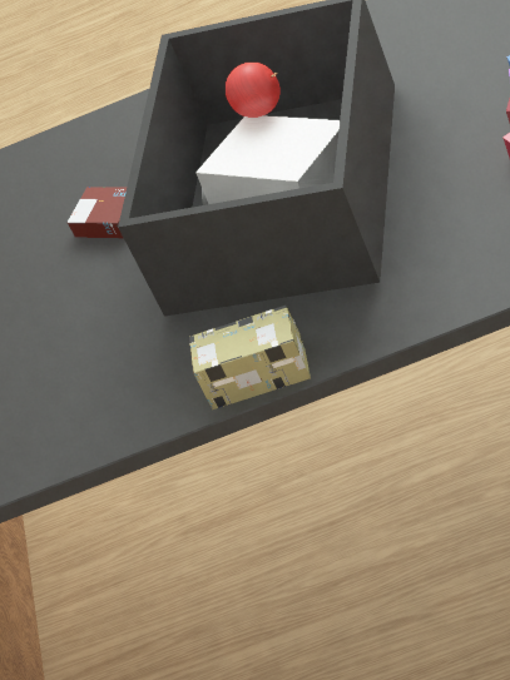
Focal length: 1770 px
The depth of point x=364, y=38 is 2.4 meters.
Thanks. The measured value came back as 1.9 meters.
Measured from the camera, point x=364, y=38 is 1.9 meters away.
